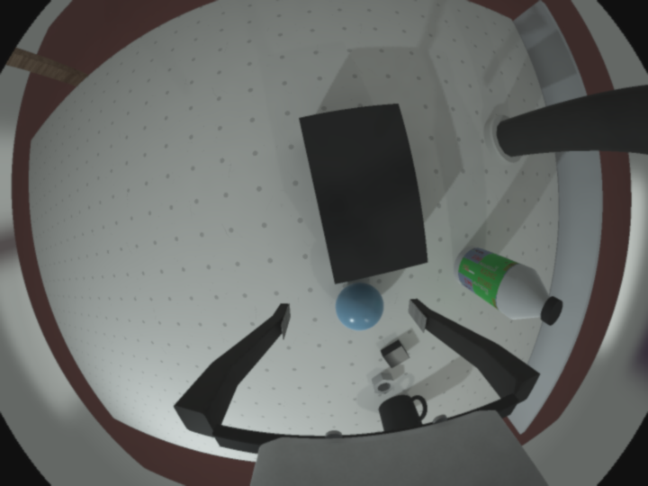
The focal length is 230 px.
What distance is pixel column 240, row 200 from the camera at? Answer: 30.2 centimeters
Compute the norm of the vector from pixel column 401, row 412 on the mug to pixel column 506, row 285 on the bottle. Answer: 31.1 centimeters
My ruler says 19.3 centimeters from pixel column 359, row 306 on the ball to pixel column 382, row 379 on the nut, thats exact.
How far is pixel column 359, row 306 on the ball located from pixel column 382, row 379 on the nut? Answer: 19.3 centimeters
